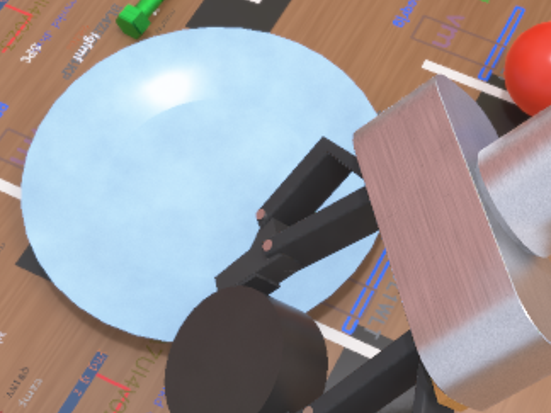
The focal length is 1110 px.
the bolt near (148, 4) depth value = 73.1 cm
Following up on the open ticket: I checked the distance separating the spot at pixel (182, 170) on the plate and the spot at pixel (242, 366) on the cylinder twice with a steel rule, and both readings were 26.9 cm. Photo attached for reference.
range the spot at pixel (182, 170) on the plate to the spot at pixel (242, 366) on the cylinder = 26.9 cm
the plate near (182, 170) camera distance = 63.6 cm
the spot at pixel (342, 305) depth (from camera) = 59.1 cm
